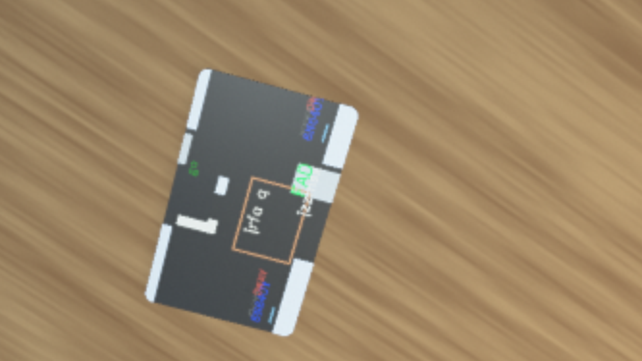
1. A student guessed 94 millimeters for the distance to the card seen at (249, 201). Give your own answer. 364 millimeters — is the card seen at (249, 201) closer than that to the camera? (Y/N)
Y.
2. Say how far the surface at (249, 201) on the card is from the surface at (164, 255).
About 36 millimeters.
